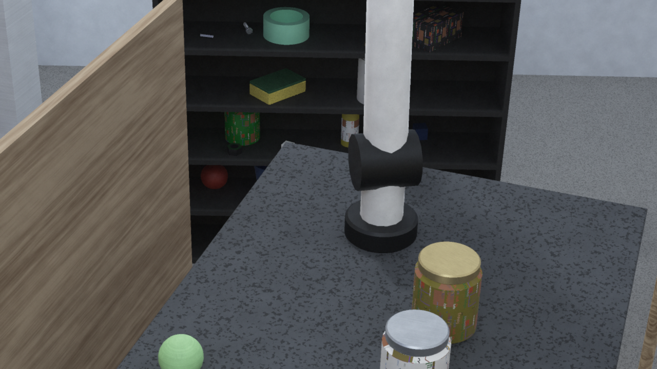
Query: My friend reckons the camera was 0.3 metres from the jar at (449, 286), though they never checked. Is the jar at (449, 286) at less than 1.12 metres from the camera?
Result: No.
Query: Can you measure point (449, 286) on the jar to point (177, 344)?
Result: 0.35 metres.
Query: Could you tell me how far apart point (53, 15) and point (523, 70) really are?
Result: 1.54 metres.
